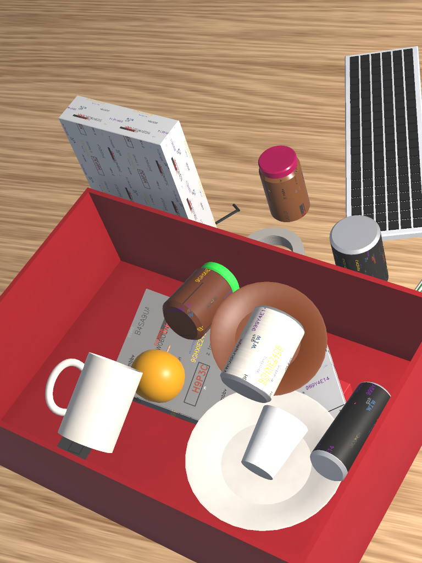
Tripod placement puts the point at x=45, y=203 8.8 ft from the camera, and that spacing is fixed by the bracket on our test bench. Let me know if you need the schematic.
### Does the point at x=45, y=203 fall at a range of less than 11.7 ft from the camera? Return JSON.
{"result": true}

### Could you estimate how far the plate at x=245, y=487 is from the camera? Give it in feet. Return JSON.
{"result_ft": 6.5}

